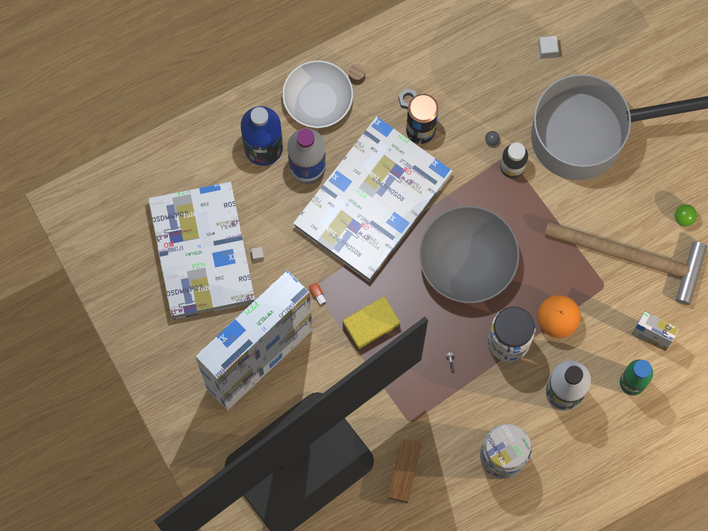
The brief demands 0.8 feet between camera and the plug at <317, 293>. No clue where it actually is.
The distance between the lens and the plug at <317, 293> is 12.3 feet.
